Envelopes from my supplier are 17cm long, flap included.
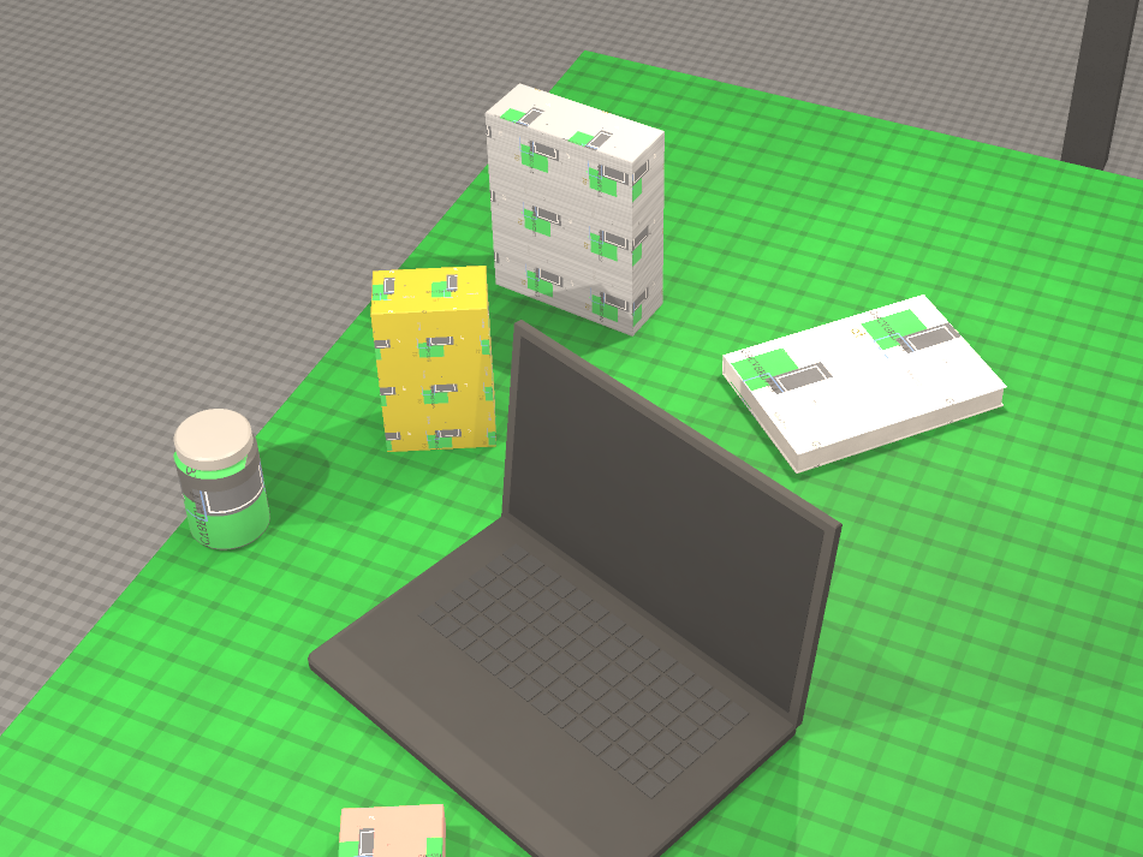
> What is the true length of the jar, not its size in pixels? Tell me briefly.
The overall length of the jar works out to 12cm.
